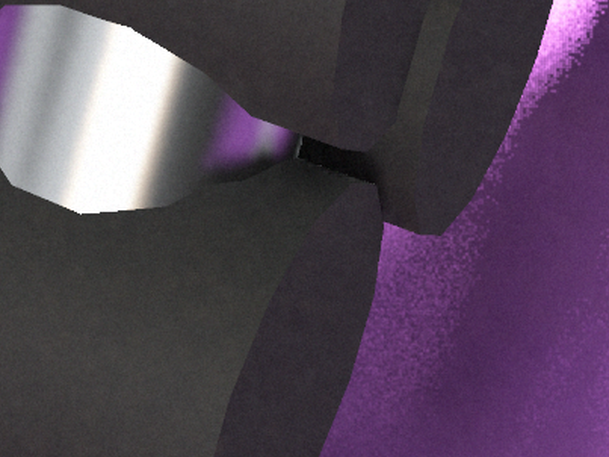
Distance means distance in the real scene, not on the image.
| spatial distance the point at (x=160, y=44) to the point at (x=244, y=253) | 5 centimetres |
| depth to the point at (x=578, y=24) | 100.7 centimetres |
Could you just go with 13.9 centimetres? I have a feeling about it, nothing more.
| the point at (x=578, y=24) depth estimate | 100.7 centimetres |
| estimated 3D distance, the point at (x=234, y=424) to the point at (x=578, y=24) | 36.7 centimetres |
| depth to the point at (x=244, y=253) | 67.4 centimetres |
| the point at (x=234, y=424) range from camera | 67.5 centimetres |
